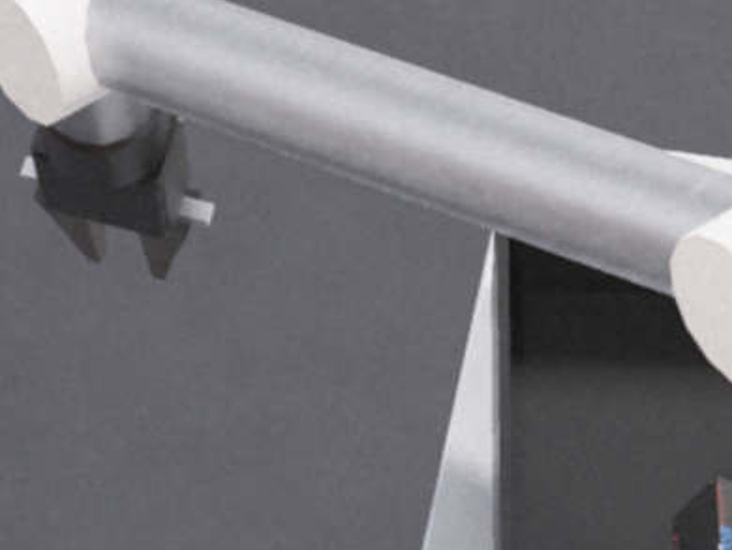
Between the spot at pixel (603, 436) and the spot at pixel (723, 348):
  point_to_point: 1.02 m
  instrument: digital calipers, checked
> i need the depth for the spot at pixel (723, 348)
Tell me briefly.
Depth: 2.32 m.
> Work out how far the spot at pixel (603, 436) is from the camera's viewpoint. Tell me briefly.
The camera is 3.34 m from the spot at pixel (603, 436).
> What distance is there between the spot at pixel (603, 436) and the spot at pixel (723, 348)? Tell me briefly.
The answer is 1.02 m.
